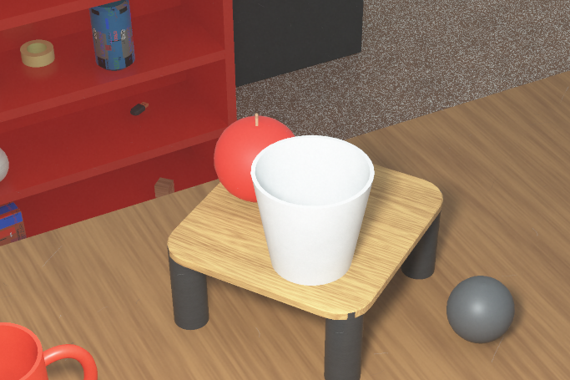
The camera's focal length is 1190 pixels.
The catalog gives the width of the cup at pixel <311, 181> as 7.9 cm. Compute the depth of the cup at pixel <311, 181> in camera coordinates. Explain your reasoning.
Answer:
Physical size ≈ 7.9 cm (from the question)
Edges: (256, 195), (361, 222)
Apparent size = sqrt((361 - 256)^2 + (222 - 195)^2) = 108 px
Depth = focal length * physical size / apparent size = 1190 * 7.9 / 108 = 87.0 cm
